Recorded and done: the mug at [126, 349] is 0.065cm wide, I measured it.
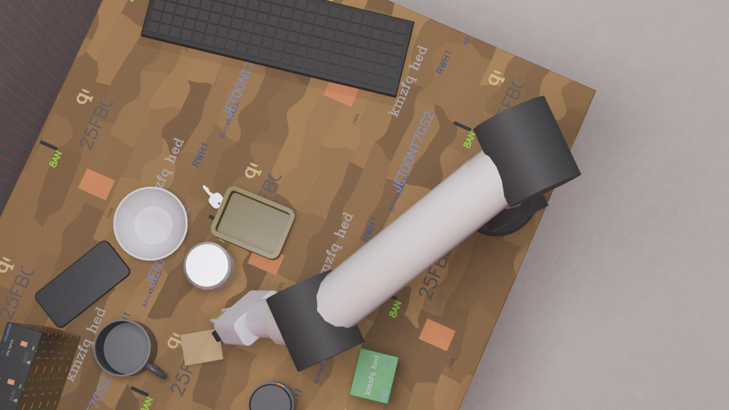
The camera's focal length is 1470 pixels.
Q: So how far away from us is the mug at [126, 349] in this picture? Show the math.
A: 0.065cm can't be right, so I'll go by the picture.
Physical size: about 10.1 cm
Endpoints: (93, 345), (157, 350)
Apparent size = sqrt((157 - 93)^2 + (350 - 345)^2) = 64 px
Depth = focal length * physical size / apparent size = 1470 * 10.1 / 64 = 232.0 cm
